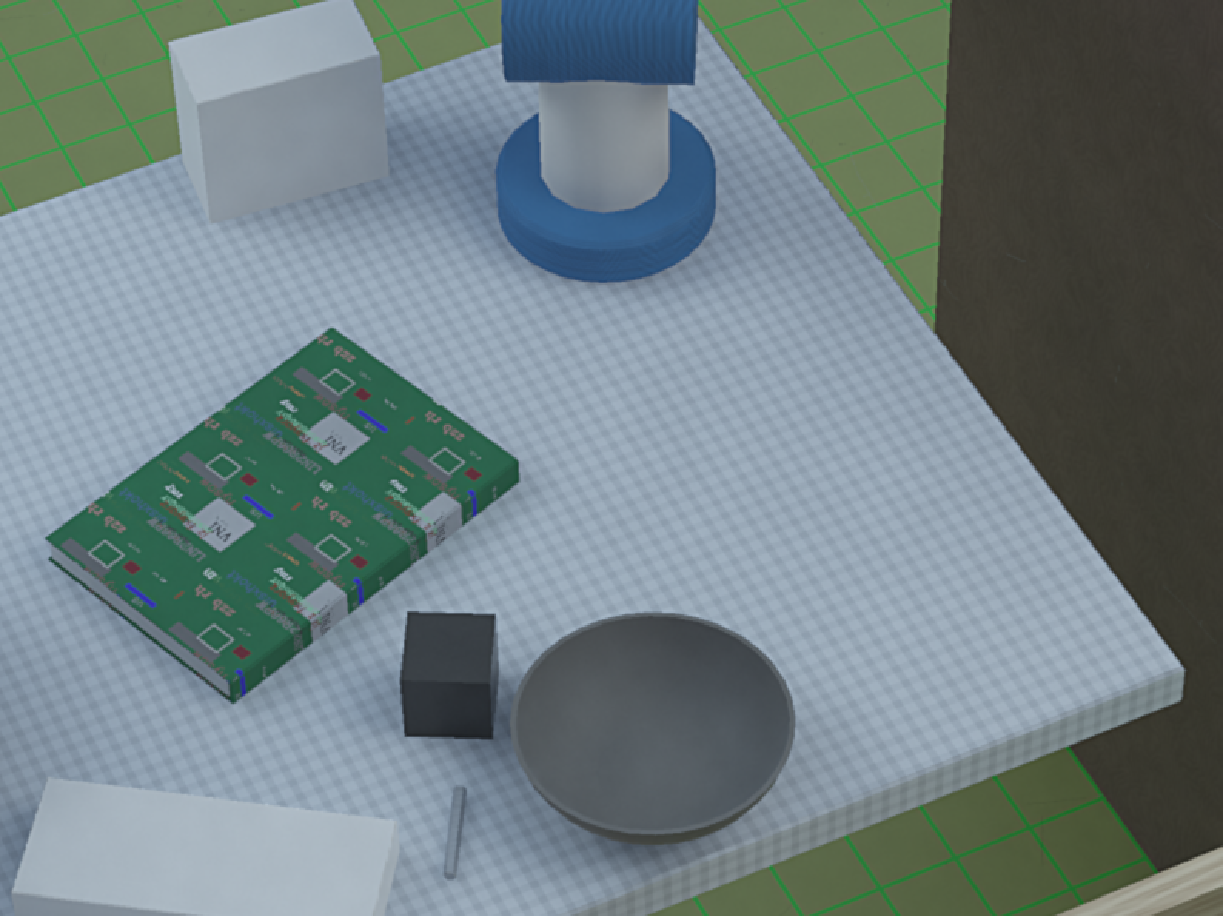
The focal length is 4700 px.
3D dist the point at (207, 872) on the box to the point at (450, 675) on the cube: 17 centimetres
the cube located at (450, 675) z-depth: 248 centimetres
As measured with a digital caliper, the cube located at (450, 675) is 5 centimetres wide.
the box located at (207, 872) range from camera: 236 centimetres
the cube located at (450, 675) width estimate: 5 centimetres
